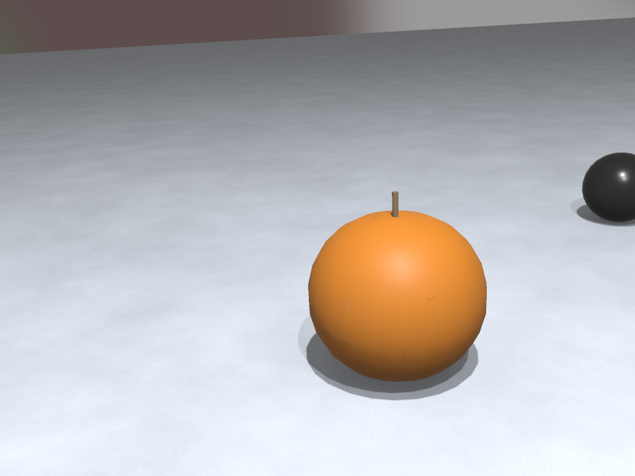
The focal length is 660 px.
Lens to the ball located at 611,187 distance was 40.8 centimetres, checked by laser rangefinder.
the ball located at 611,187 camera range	40.8 centimetres
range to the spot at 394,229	23.9 centimetres
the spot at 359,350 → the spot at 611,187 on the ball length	25 centimetres
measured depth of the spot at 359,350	23.6 centimetres
